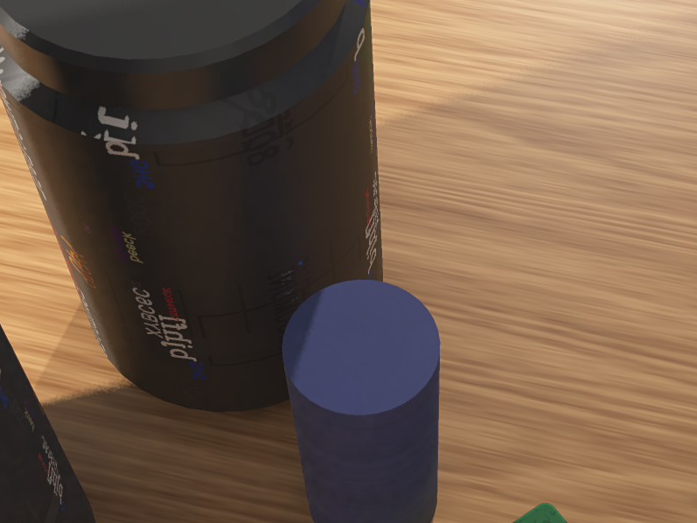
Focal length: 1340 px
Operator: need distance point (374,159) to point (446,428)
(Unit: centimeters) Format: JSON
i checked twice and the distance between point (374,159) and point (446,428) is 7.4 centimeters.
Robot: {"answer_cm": 7.4}
